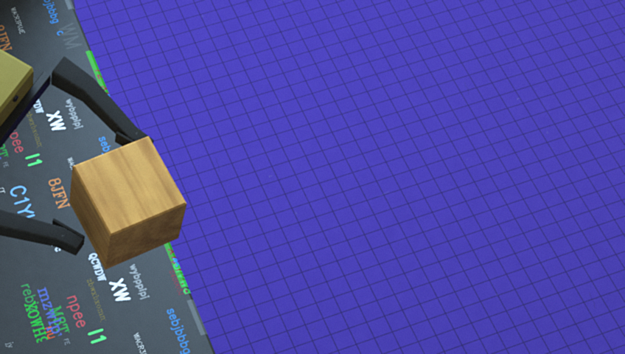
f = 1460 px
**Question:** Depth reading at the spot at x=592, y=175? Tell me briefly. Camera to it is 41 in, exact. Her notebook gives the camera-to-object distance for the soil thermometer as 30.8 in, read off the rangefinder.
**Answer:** 41 in from the camera.

